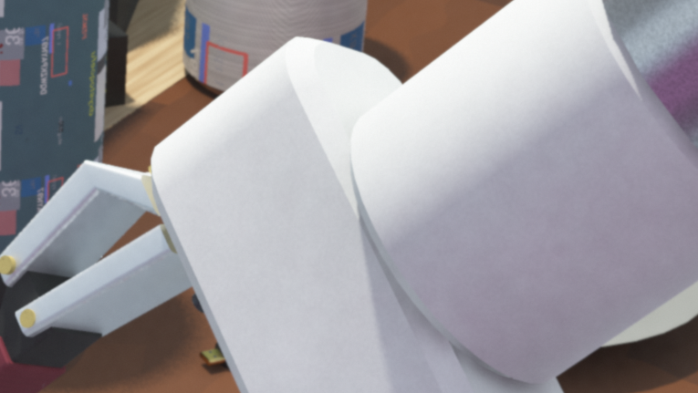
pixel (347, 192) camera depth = 54 centimetres
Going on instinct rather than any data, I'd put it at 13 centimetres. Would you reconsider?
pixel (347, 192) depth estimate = 54 centimetres
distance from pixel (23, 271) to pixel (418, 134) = 13 centimetres
